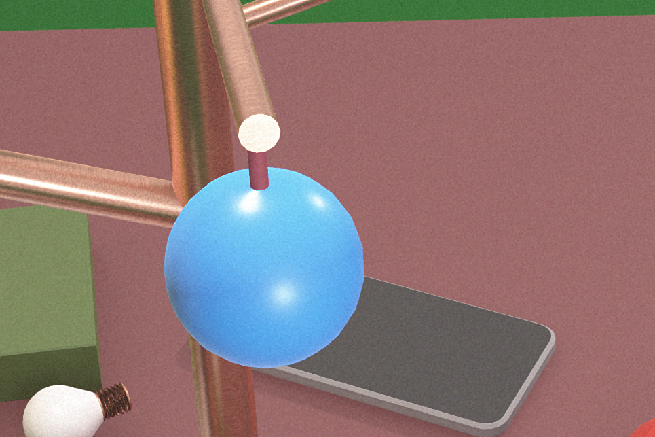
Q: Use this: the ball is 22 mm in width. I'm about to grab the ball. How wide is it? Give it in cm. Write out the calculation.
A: Physical size = 2.2 cm (as stated)
So the width is 2.2 cm.
